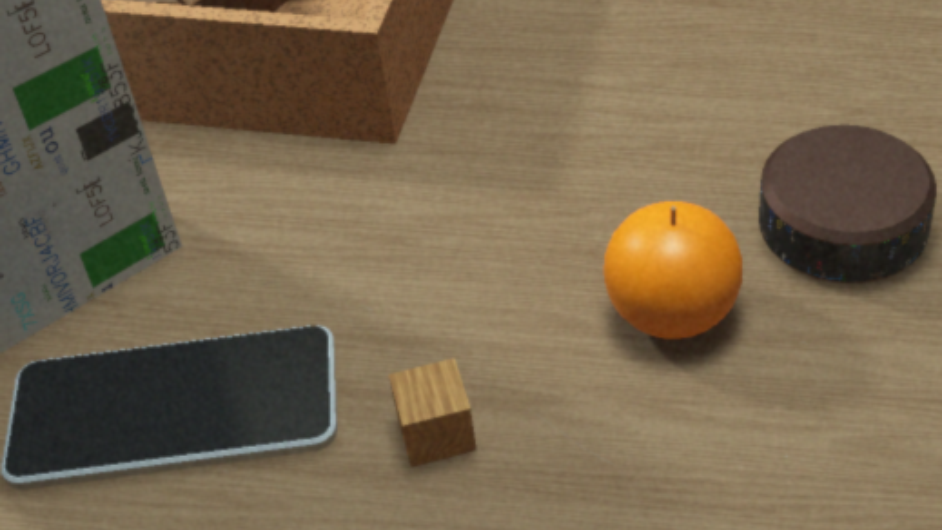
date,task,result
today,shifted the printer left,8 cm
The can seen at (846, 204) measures 8 cm across.
